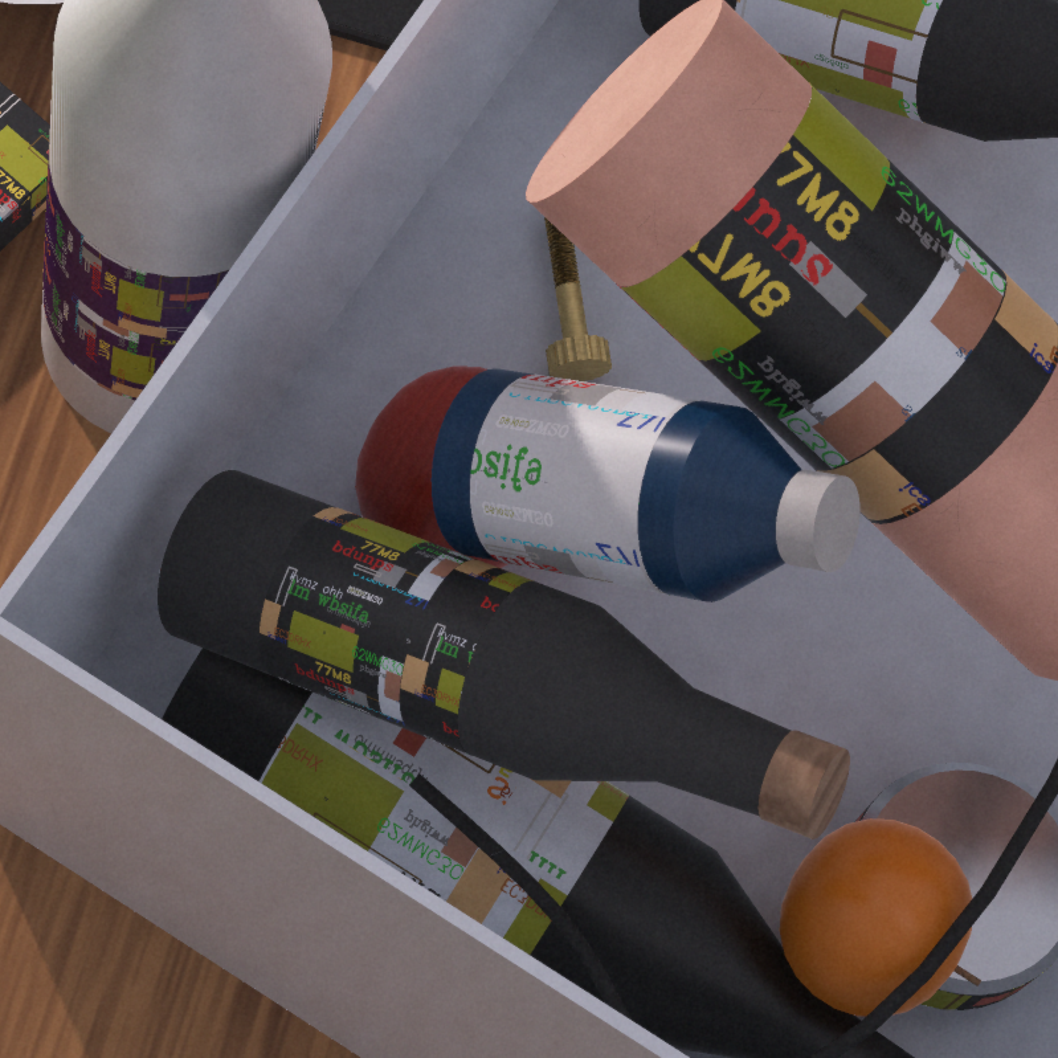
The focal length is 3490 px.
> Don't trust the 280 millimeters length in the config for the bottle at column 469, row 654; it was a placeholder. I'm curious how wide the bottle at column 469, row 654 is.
59 millimeters
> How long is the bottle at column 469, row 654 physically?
236 millimeters
